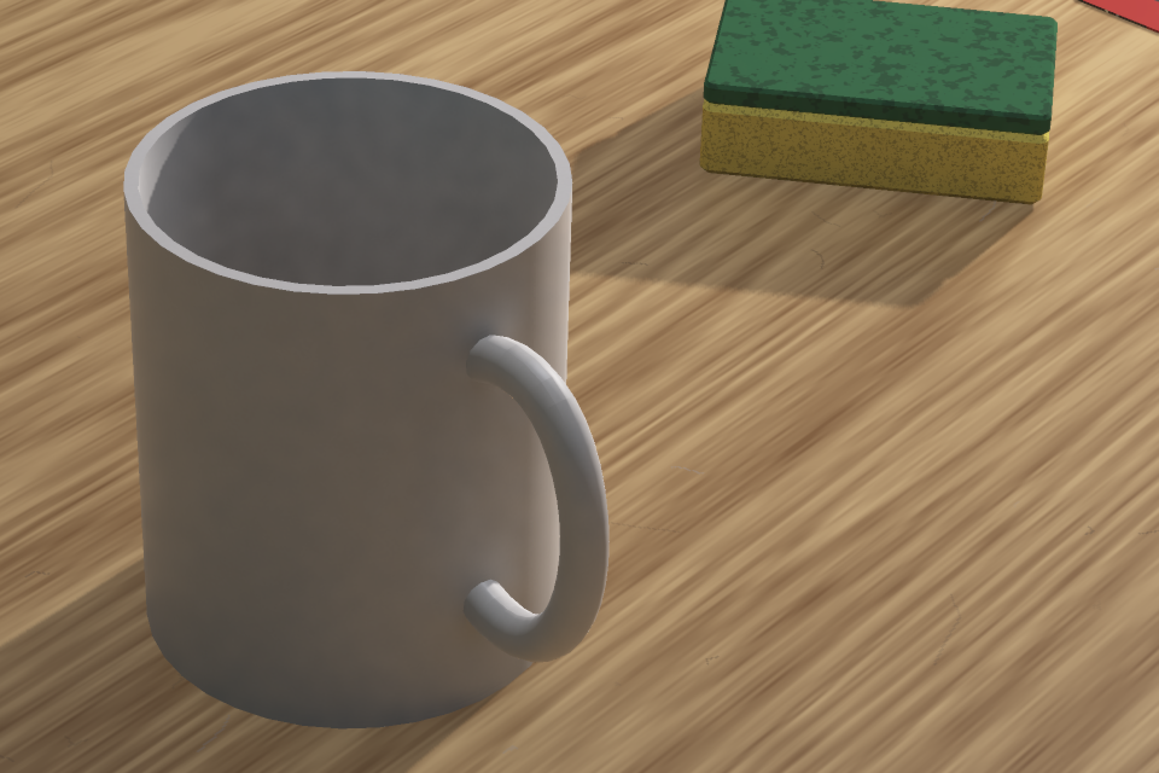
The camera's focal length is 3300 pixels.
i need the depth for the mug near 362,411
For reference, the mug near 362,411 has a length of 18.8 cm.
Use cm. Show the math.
Real size ≈ 18.8 cm (your figure)
Opposite edges: (350, 71), (386, 725)
Size in pixels = √((386 - 350)² + (725 - 71)²) = 655 px
Depth = focal length · real size / size in pixels = 3300 · 18.8 / 655 = 94.7 cm
